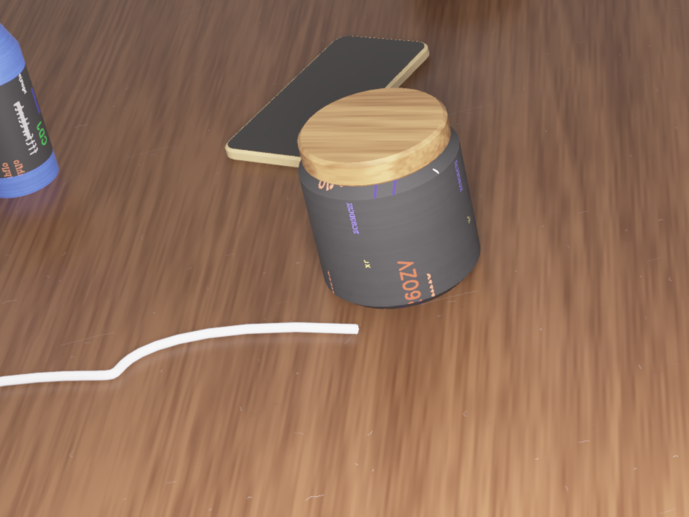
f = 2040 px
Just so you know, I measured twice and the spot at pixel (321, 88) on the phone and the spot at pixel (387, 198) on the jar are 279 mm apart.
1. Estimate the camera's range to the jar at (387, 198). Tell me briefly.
Depth: 1075 mm.
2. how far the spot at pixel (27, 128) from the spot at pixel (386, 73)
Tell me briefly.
I get 237 mm.
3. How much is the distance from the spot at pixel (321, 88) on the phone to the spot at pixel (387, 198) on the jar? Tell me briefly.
I'll go with the given 279 mm.
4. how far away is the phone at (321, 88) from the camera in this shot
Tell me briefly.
Depth: 1340 mm.
